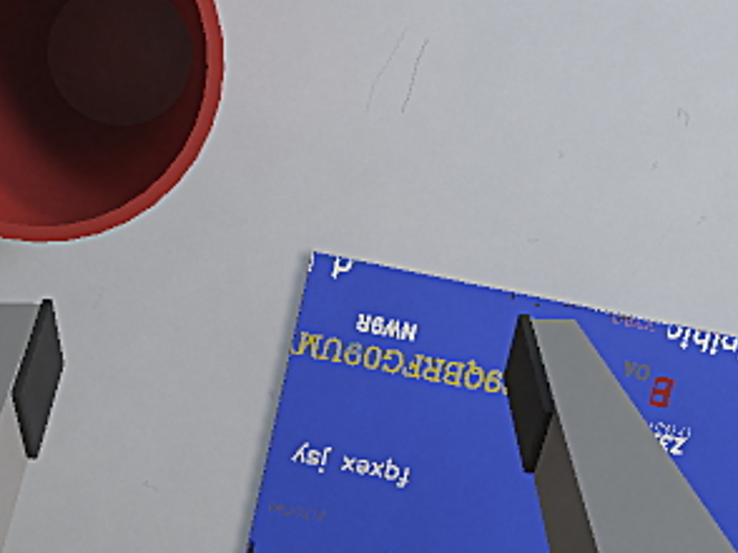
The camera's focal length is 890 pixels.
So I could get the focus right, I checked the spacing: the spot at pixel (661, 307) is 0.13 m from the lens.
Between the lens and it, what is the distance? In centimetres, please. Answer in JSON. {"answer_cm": 13}
